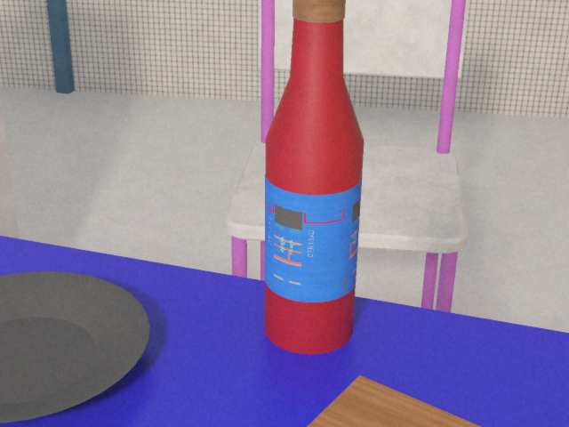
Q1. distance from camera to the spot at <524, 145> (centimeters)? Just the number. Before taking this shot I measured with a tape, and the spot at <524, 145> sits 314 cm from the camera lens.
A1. 314

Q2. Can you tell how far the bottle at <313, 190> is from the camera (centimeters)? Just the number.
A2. 52.4

